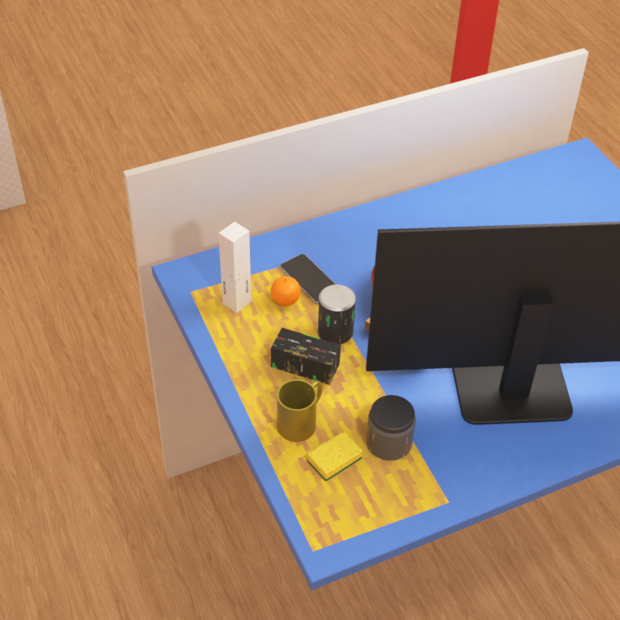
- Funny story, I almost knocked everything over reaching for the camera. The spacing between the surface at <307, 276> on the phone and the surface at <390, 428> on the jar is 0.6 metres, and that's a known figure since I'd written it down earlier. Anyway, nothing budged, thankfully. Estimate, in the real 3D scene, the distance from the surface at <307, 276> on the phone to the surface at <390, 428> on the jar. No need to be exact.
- 0.6 metres.
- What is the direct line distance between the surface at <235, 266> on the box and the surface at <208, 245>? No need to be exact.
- 0.4 metres.
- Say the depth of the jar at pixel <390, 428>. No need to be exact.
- 2.3 metres.
